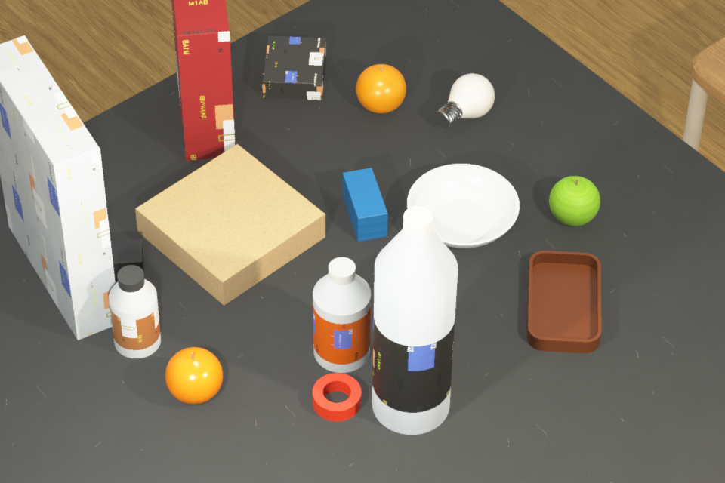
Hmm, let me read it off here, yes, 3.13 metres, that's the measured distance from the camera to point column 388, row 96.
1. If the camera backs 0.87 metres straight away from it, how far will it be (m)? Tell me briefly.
Going by the figure you gave, it's 4 metres.
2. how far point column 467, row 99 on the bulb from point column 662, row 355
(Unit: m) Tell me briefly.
Straight line: 0.49 metres.
